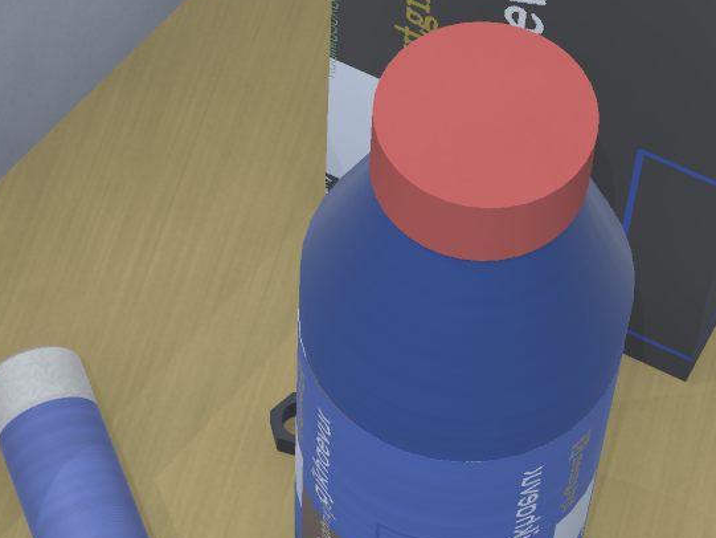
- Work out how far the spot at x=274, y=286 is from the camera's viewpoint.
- It's about 20.3 inches away.
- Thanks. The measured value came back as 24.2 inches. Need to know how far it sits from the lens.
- The stated value is 24.2 inches.
